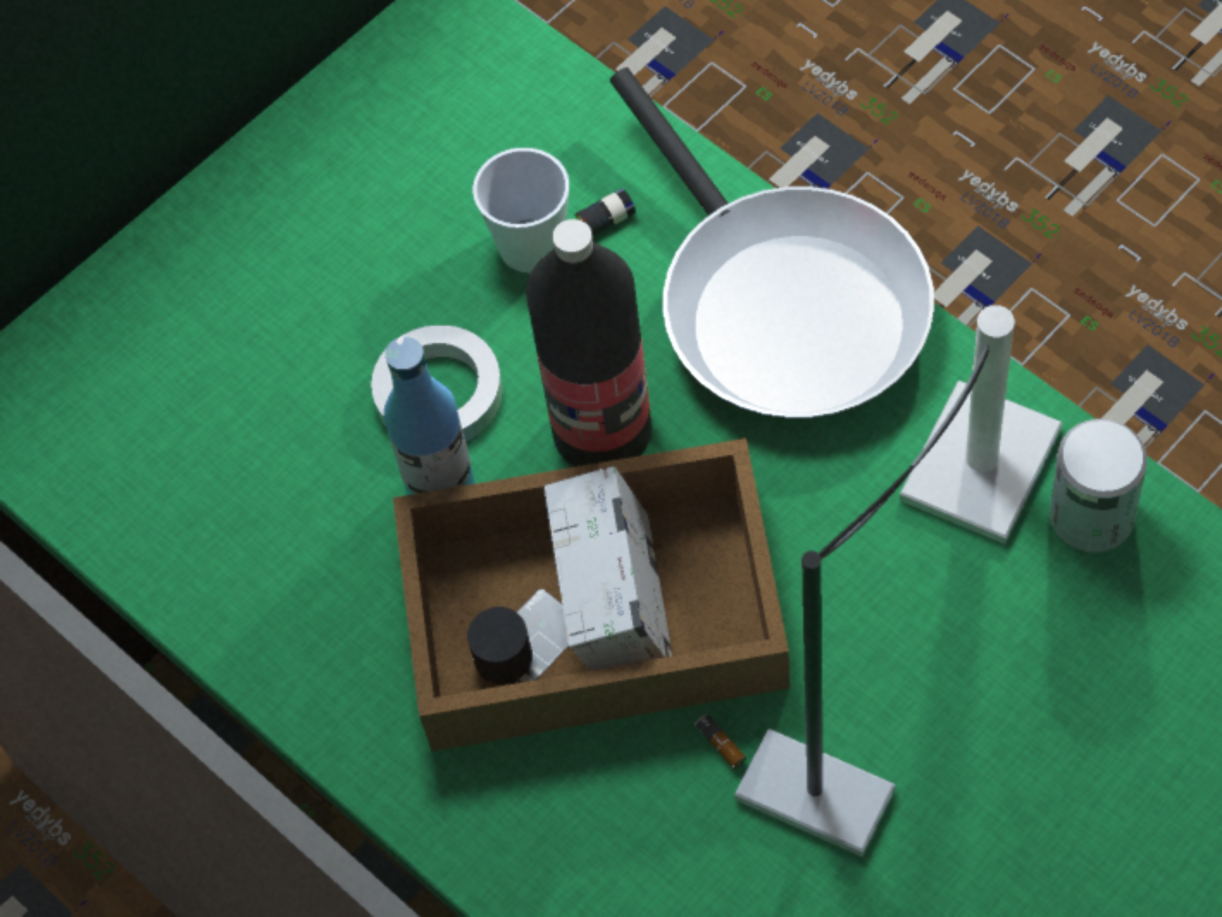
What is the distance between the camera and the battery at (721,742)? Roughly 2.15 meters
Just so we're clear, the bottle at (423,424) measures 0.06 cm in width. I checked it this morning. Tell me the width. Roughly 0.06 meters. The 0.06 cm figure must have the wrong number or unit.
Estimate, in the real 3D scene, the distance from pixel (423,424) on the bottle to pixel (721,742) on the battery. Roughly 0.36 meters
